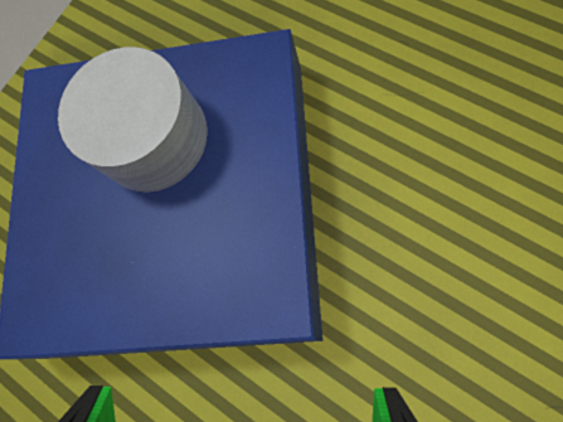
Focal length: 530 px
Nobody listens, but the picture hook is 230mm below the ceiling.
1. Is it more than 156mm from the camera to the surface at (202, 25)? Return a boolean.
true
